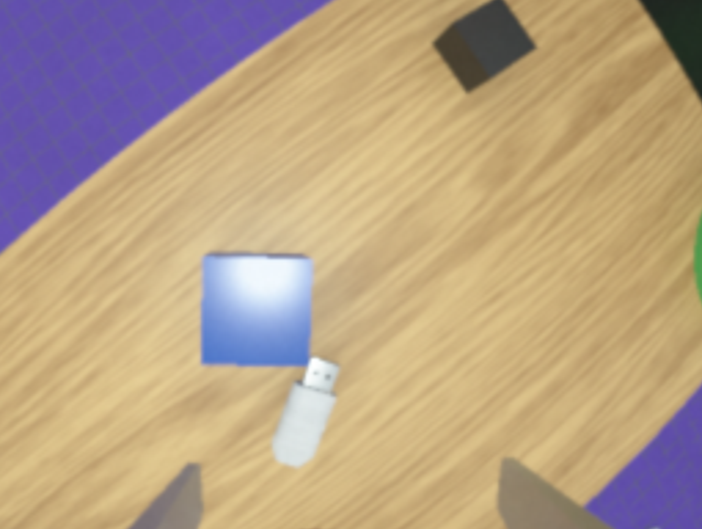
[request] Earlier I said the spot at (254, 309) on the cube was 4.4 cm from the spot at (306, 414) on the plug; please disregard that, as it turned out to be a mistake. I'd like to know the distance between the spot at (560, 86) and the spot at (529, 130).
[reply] 2.9 cm.
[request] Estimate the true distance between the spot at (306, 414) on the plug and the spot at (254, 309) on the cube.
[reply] 5.8 cm.
